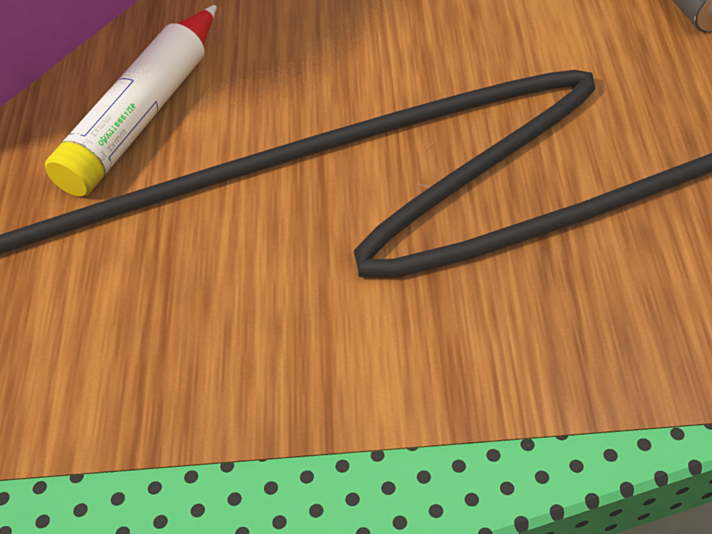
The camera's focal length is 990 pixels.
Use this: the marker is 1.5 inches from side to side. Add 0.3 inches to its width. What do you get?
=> 1.8 inches
